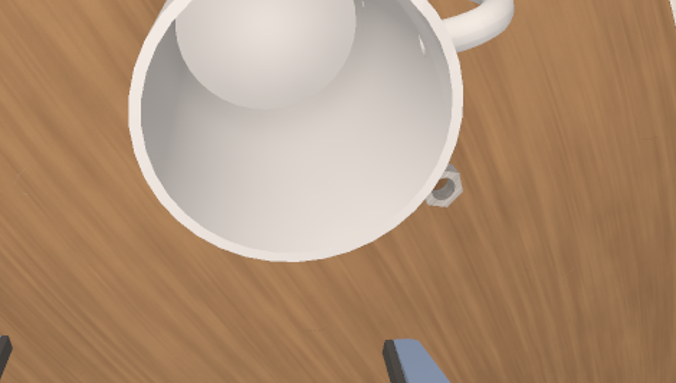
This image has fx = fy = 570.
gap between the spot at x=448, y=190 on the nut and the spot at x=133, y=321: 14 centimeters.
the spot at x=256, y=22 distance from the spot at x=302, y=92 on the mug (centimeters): 2.9
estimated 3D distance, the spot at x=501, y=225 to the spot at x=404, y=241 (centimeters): 4.3
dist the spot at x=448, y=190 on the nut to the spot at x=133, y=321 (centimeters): 14
